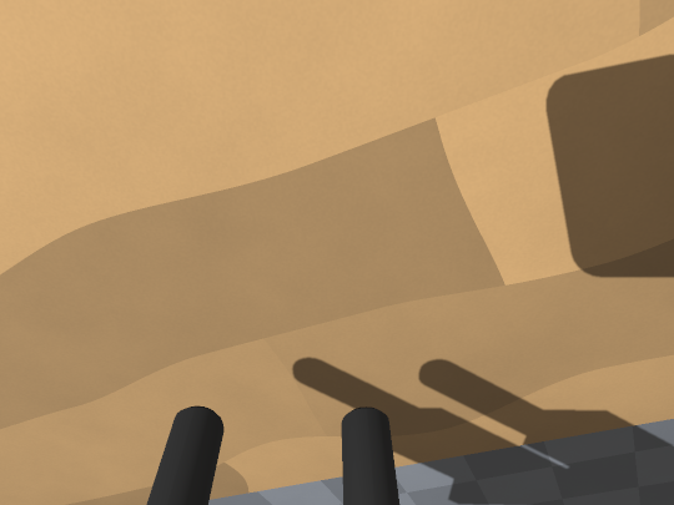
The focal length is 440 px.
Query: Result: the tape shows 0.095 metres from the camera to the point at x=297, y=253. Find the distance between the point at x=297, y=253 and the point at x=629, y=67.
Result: About 0.067 metres
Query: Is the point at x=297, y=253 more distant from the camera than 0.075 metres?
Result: Yep
